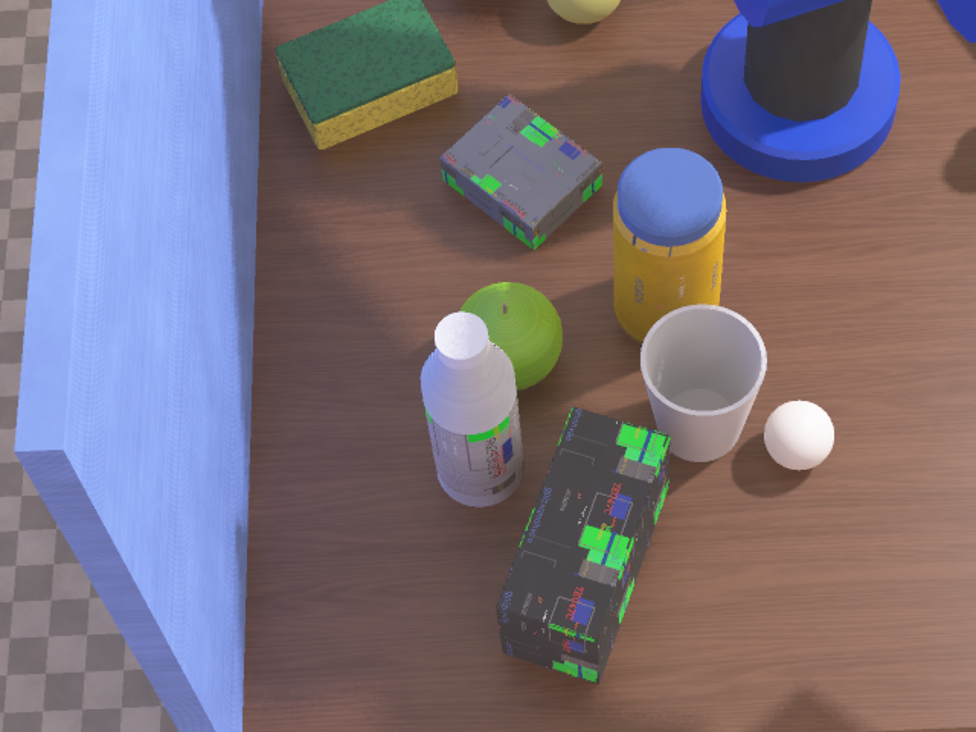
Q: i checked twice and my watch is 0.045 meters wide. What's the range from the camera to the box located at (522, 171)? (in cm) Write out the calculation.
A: True size ≈ 8.8 cm
Endpoints: (470, 130), (574, 211)
Size in the image = sqrt((574 - 470)^2 + (211 - 130)^2) = 132 px
Focal length ≈ 2170 px
Depth = focal length * true size / size in the image = 2170 * 8.8 / 132 = 144.7 cm
